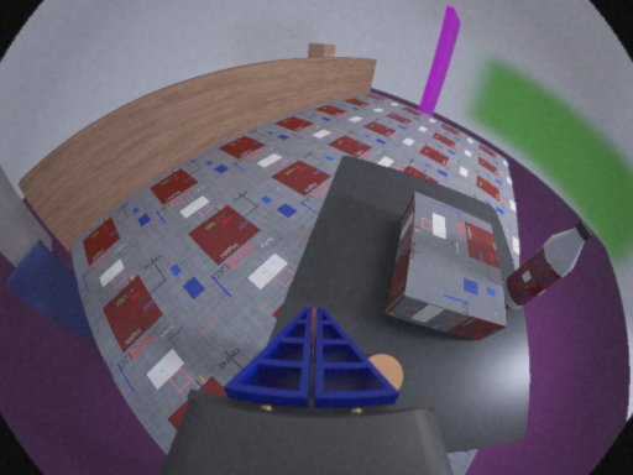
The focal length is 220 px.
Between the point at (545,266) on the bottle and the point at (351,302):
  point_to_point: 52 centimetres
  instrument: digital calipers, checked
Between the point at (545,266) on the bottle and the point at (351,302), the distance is 52 centimetres.
